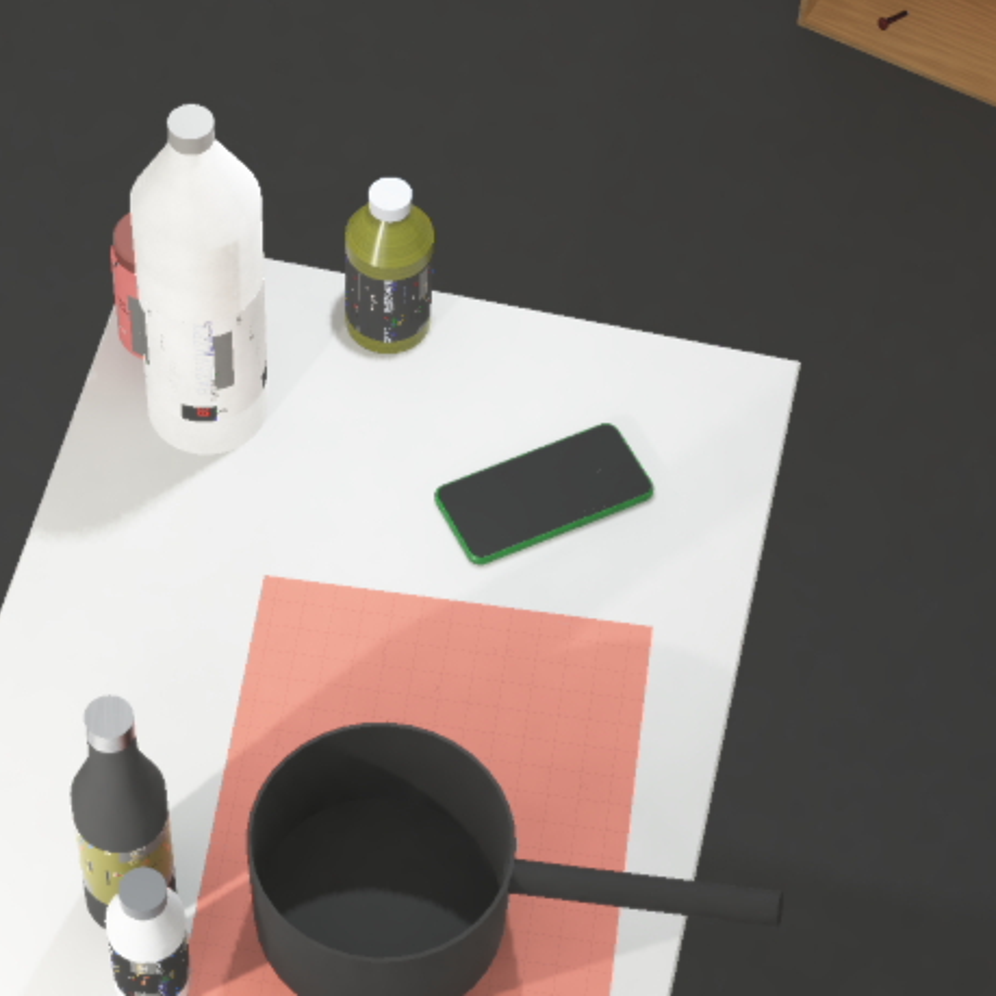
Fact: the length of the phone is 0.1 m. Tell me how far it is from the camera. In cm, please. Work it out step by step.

Actual span ≈ 10.0 cm (as stated)
Opposite edges: (452, 528), (634, 458)
Span in the image = √((634 - 452)² + (528 - 458)²) = 195 px
Focal length ≈ 3040 px
Distance = focal length · actual span / span in the image = 3040 · 10.0 / 195 = 155.9 cm
